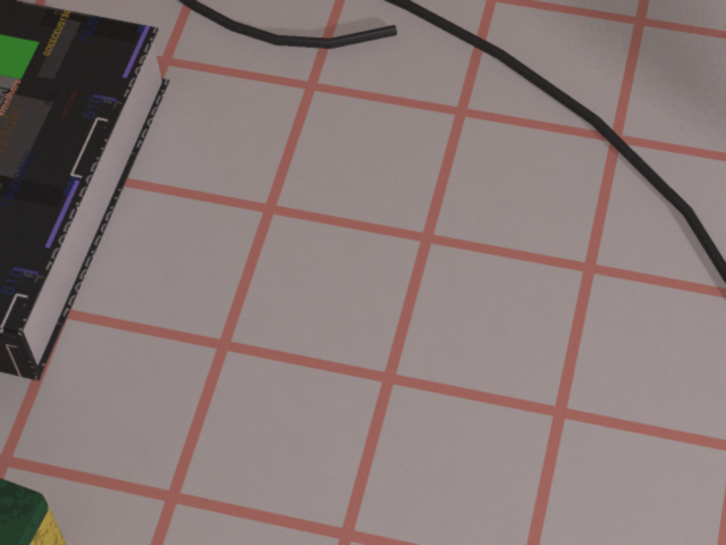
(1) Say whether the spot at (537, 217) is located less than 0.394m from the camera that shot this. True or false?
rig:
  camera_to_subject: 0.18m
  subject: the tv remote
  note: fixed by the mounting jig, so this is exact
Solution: false
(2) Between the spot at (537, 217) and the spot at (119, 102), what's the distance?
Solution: about 0.135m
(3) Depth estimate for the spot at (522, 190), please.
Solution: about 0.511m
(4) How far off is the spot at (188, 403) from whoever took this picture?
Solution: about 0.474m
